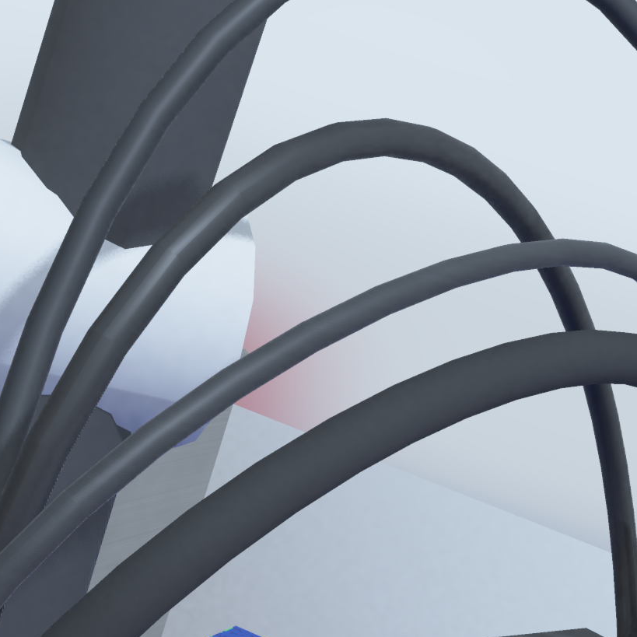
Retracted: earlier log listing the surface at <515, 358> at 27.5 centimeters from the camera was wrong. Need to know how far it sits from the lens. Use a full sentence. The range from the camera to the surface at <515, 358> is 43.8 centimeters.
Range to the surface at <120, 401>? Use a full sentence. The surface at <120, 401> has a depth from the camera of 51.2 centimeters.
